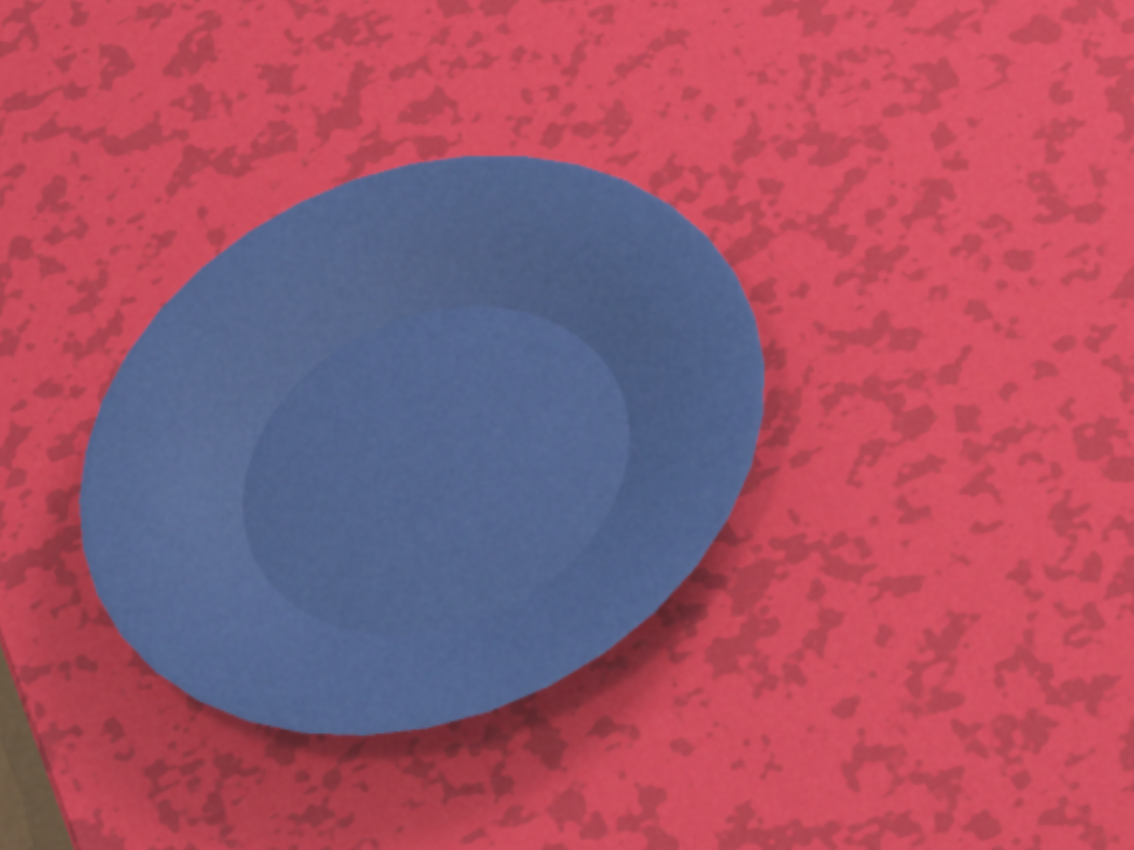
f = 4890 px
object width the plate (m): 0.2
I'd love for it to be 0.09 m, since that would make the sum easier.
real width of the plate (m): 0.2
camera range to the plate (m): 1.42
